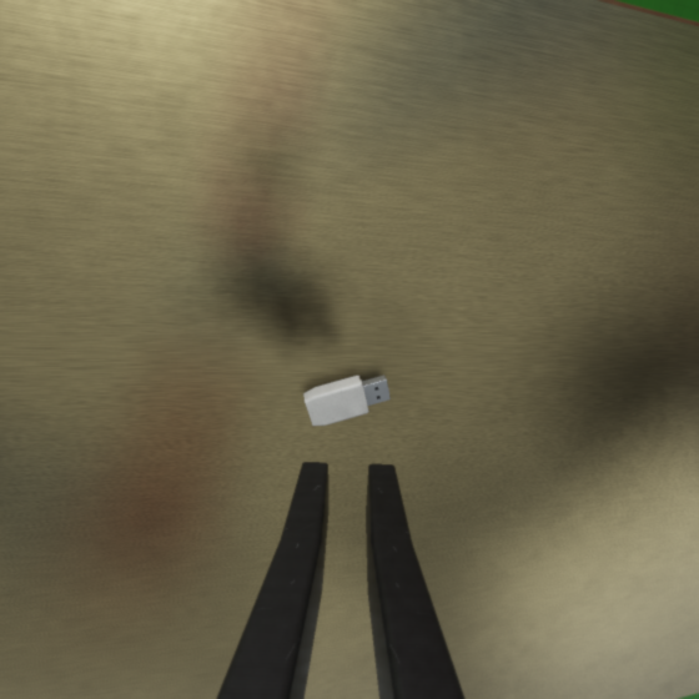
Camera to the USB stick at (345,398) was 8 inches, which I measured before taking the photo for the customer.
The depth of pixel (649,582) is 16 inches.
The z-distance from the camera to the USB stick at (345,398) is 8 inches.
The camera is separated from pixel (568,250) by 8 inches.
